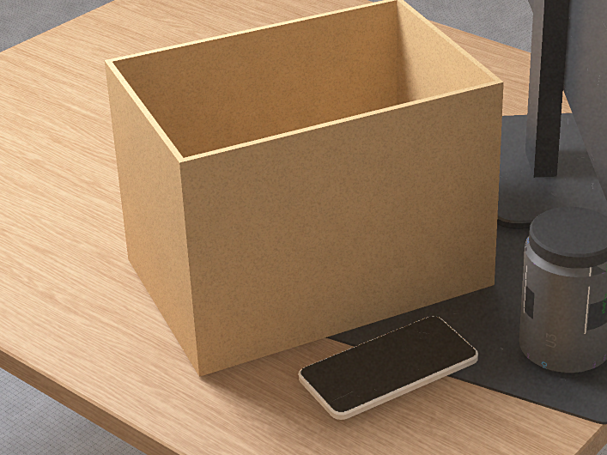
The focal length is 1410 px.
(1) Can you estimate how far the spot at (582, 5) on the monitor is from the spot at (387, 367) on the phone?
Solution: 39.2 centimetres
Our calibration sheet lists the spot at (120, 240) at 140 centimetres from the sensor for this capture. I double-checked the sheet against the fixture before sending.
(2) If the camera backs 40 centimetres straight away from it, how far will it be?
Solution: 180 centimetres
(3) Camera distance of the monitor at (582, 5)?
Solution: 128.6 centimetres
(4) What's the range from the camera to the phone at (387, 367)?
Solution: 120.7 centimetres
